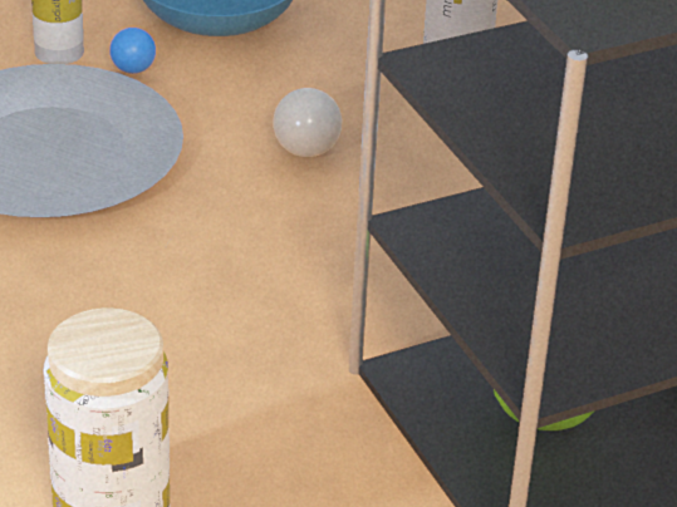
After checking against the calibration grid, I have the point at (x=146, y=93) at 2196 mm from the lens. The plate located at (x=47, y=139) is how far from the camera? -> About 2146 mm.
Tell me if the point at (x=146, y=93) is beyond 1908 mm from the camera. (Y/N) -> Y.
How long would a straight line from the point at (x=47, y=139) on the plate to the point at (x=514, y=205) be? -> About 774 mm.
